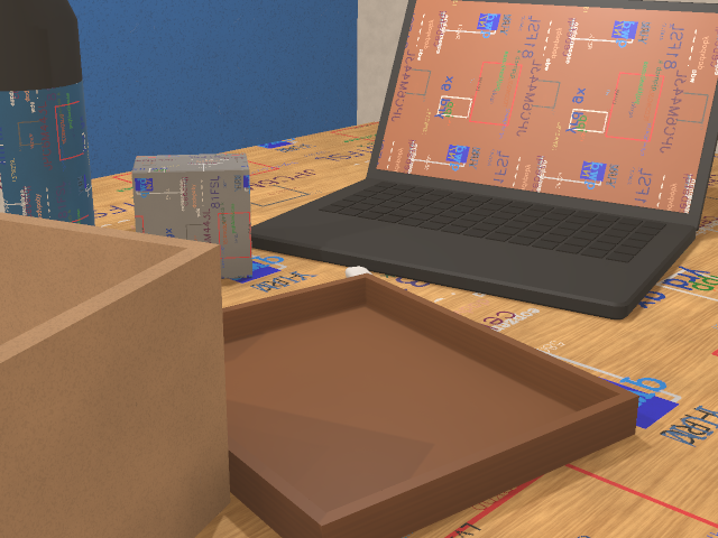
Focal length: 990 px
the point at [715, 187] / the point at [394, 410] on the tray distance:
0.579 m
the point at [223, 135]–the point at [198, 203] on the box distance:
0.631 m
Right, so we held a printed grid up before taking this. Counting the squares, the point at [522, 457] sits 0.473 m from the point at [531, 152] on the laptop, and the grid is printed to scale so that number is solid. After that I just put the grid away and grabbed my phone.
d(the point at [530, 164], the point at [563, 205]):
0.05 m
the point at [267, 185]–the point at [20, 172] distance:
0.397 m
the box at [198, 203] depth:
0.692 m
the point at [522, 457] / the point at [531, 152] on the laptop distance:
0.473 m
